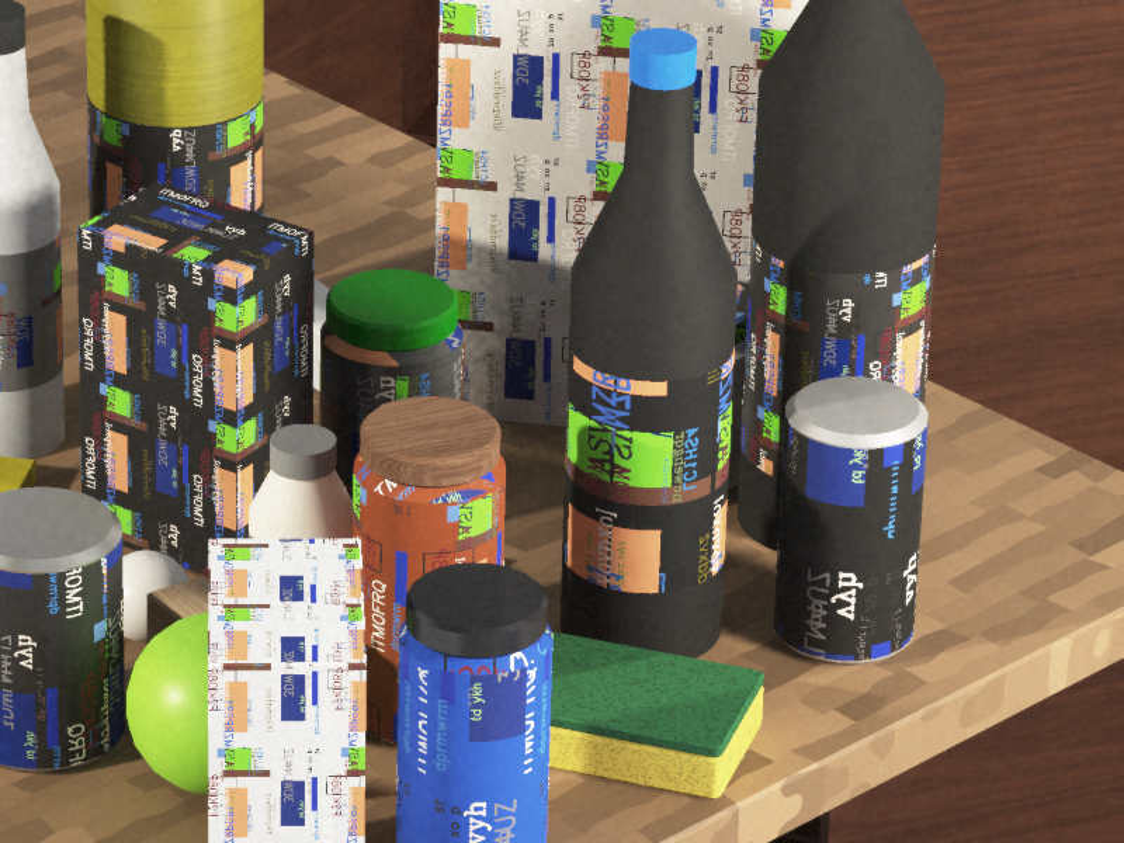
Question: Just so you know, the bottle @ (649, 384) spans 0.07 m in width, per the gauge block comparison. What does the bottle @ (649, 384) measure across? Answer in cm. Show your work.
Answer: Actual span ≈ 7.0 cm, as given
Answer: 7.0 cm
